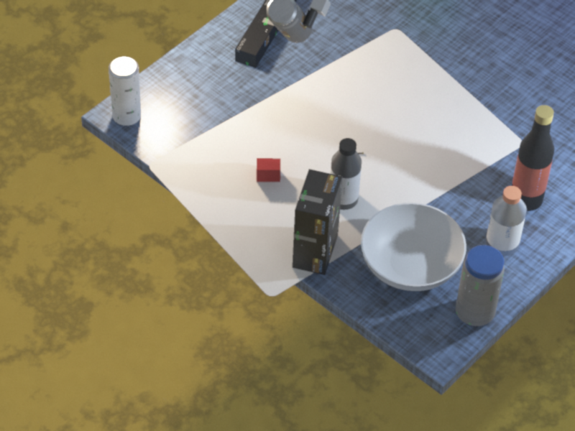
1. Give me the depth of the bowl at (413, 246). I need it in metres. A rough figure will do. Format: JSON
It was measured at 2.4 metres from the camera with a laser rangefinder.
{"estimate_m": 2.4}
